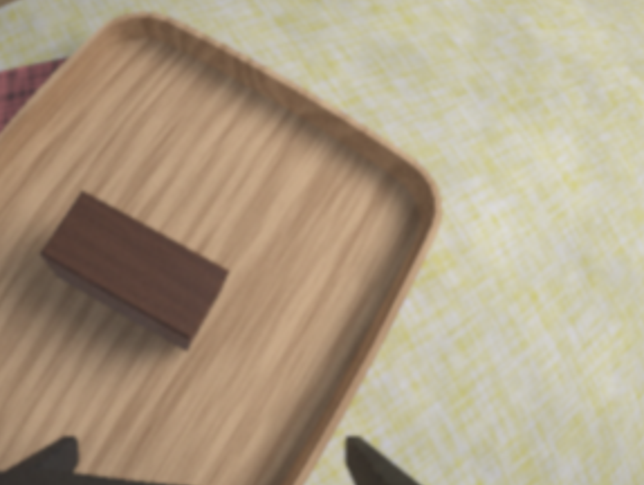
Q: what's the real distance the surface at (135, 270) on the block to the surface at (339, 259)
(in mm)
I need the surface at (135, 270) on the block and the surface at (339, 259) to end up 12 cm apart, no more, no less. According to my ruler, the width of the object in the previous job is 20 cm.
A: 90
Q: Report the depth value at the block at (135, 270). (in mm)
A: 161
